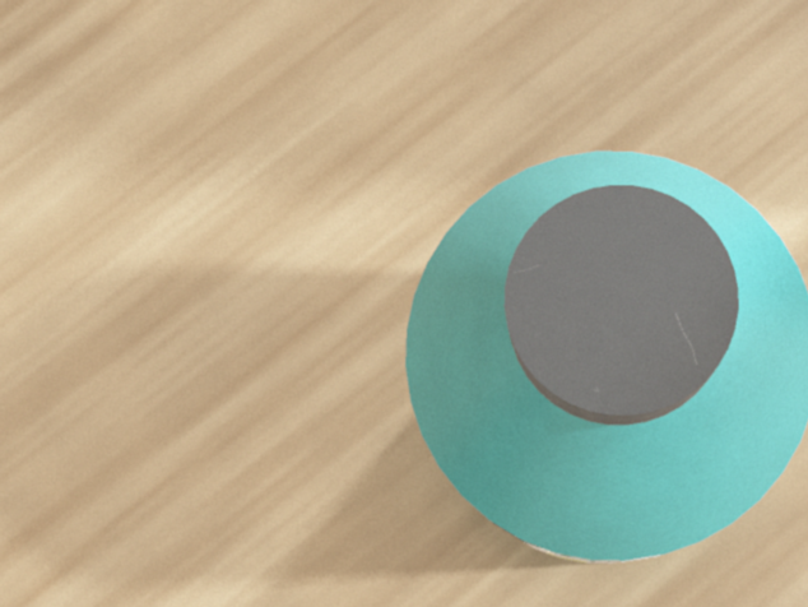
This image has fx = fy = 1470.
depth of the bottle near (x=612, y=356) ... 18.7 cm
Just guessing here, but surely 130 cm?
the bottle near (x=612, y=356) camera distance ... 18.7 cm
